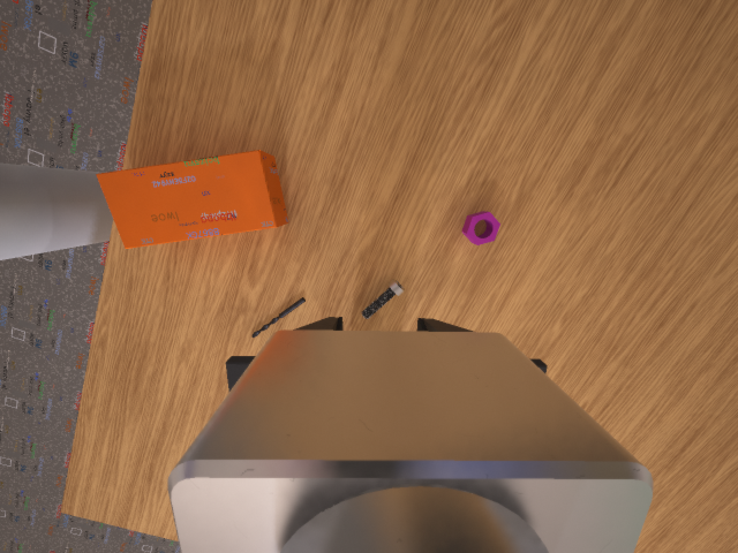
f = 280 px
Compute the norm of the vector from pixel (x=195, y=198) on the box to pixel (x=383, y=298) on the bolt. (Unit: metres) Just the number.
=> 0.17
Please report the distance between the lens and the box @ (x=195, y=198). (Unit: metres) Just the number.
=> 0.205
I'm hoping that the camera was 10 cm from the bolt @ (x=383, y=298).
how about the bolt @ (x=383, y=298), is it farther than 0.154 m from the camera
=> Yes
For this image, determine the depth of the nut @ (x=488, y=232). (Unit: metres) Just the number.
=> 0.246
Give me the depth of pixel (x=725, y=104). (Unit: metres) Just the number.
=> 0.228
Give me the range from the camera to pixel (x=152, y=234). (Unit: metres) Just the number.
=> 0.211
